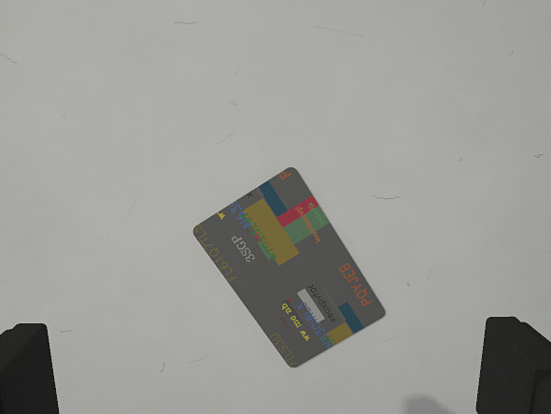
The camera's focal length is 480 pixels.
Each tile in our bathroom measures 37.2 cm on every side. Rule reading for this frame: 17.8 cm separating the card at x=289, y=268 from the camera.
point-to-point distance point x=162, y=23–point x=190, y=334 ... 11.2 cm
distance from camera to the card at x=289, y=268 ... 17.8 cm
